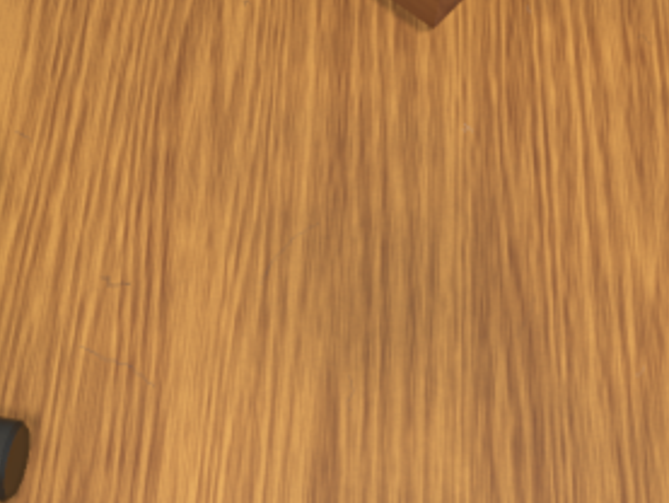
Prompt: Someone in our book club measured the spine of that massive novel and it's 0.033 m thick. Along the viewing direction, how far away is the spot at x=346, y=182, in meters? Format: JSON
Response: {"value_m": 0.258}

